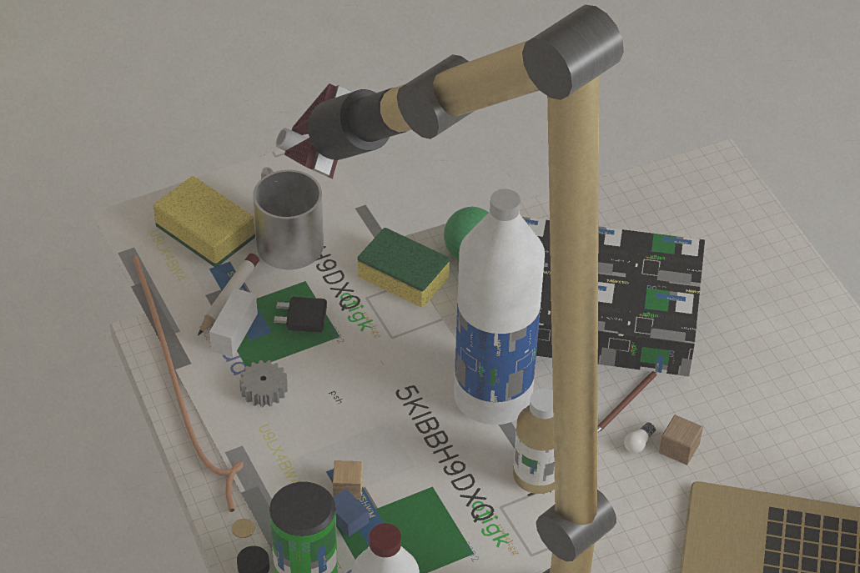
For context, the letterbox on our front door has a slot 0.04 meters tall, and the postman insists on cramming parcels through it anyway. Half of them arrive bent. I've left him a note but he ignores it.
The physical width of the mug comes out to 0.08 meters.
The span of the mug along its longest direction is 0.12 meters.
